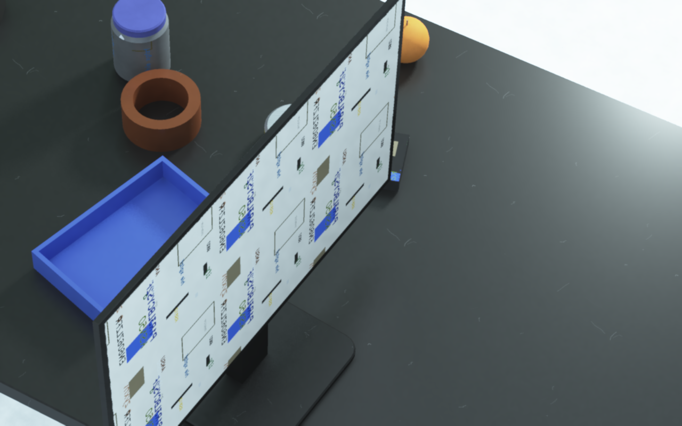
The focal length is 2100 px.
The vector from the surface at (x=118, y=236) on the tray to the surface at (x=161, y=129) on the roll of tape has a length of 16 cm.
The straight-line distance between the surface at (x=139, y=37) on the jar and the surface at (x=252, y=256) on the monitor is 55 cm.
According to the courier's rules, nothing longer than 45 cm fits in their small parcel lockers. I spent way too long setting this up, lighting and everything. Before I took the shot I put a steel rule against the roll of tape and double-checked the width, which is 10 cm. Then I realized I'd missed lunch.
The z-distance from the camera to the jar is 267 cm.
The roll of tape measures 10 cm across.
